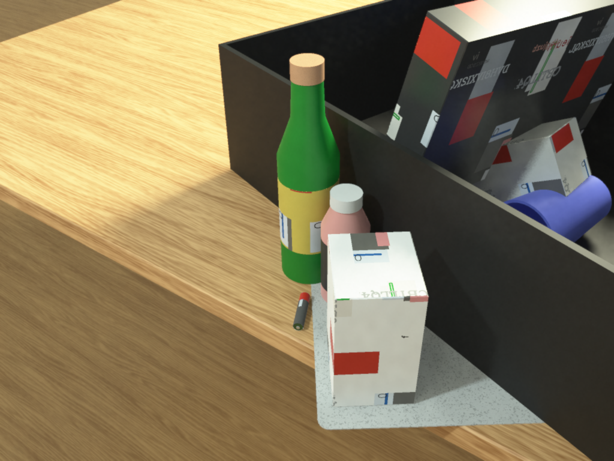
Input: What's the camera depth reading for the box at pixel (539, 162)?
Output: 66.4 centimetres
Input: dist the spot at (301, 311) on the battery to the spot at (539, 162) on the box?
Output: 28.9 centimetres
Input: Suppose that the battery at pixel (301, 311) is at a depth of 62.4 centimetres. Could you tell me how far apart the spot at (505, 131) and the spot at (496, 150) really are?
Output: 2.7 centimetres
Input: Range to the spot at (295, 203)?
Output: 61.1 centimetres
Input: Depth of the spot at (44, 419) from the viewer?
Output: 148.8 centimetres
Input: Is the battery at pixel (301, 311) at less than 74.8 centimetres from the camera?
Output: yes
